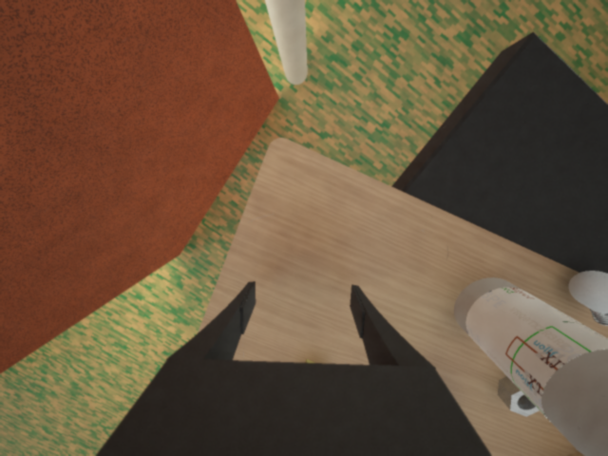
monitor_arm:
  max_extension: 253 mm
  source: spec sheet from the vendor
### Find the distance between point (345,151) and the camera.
1042 mm

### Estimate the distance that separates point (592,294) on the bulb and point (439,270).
91 mm

